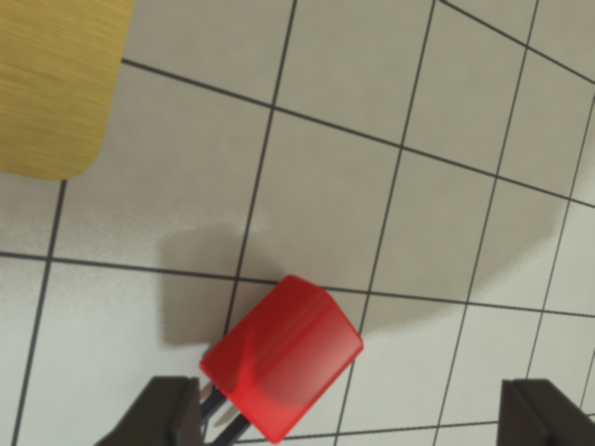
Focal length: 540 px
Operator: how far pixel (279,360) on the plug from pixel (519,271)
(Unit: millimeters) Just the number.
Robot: 141
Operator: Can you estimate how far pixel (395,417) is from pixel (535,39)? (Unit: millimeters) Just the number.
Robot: 167
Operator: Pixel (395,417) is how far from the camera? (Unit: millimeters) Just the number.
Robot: 217
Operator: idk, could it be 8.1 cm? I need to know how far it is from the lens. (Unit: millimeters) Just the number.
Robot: 217
